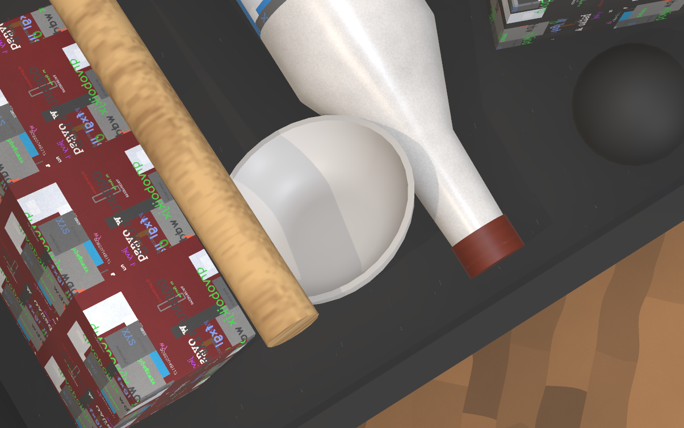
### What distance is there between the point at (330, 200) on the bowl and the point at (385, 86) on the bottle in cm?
6.1

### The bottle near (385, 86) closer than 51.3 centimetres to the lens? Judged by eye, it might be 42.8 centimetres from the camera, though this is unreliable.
Nope.

